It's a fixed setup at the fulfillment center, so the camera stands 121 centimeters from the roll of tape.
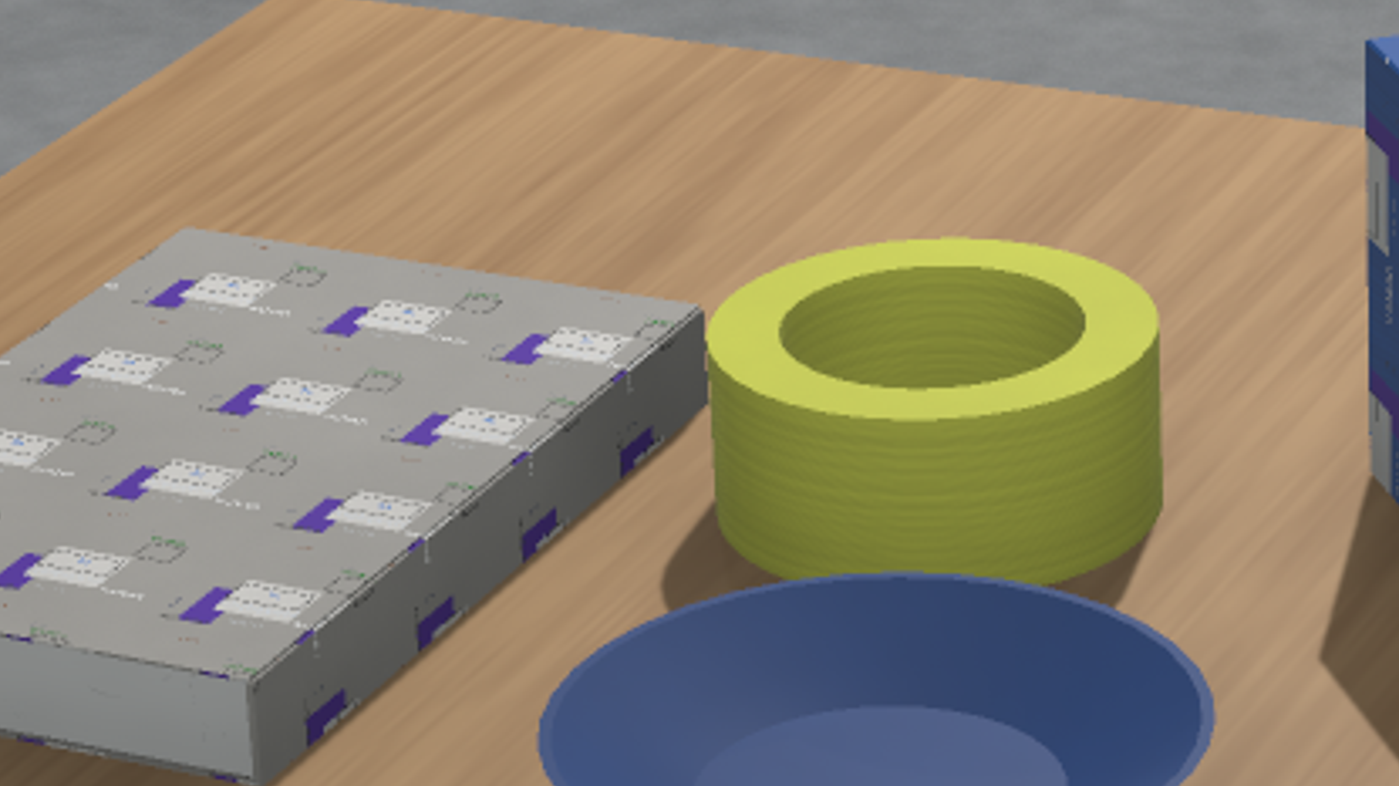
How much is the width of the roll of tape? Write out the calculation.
Distance = 121.0 cm (from the question)
Opposite edges: (712, 413), (1157, 413)
Apparent size = 1157 - 712 = 445 px
Focal length ≈ 6170 px
True size = distance · apparent size / focal length = 121.0 · 445 / 6170 = 8.7 cm
